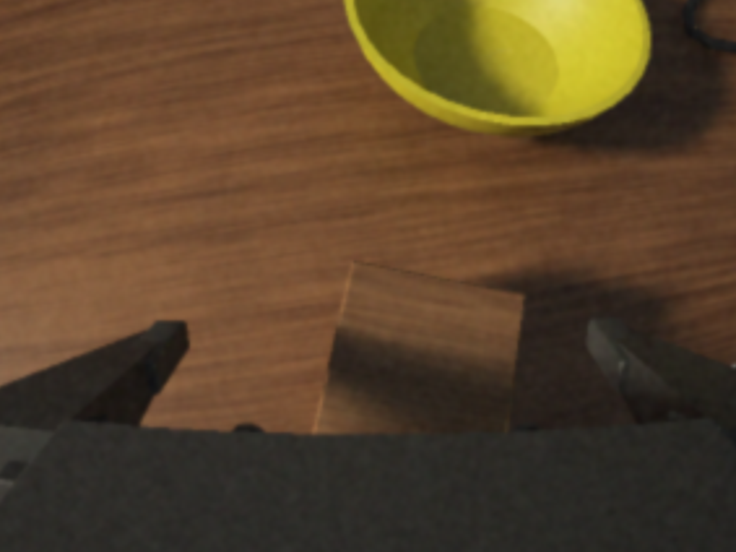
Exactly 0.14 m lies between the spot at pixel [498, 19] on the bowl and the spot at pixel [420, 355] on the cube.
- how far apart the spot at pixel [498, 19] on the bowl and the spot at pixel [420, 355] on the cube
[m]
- 0.14 m
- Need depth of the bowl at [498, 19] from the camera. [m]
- ~0.21 m
